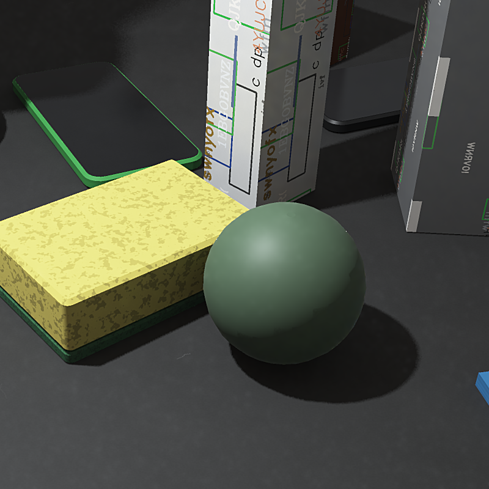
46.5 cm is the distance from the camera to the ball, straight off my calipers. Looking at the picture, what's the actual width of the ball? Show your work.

Distance from the camera: about 46.5 cm (from the question)
Endpoints: (210, 316), (358, 249)
Apparent size = sqrt((358 - 210)^2 + (316 - 249)^2) = 162 px
Focal length: about 930 px
True size = distance from the camera * apparent size / focal length = 46.5 * 162 / 930 = 8.1 cm
